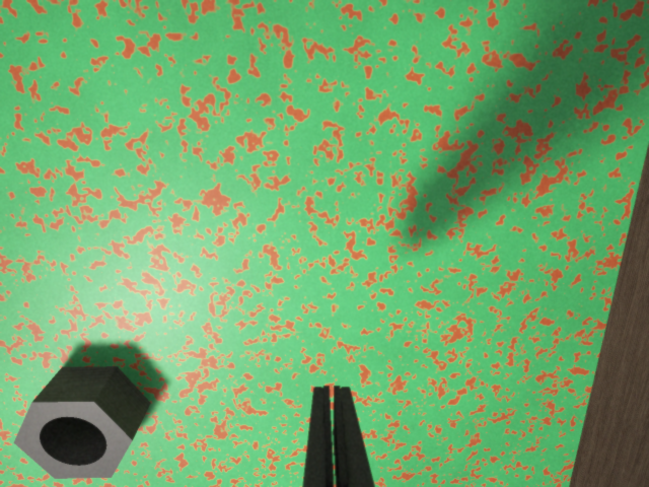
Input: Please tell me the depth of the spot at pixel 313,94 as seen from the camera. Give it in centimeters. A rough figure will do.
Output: 13 cm
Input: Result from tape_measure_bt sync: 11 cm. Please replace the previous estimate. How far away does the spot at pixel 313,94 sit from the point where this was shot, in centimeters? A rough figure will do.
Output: 11 cm
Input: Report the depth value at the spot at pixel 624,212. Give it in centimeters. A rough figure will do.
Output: 13 cm
